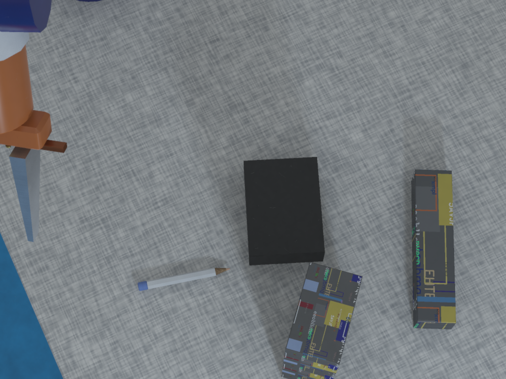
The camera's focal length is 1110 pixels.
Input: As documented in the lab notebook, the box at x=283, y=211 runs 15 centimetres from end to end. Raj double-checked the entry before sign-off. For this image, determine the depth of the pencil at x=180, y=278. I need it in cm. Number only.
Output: 156
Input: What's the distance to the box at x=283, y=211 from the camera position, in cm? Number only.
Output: 156
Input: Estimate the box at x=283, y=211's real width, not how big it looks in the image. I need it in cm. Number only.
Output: 11
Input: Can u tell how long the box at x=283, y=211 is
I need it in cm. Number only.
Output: 15
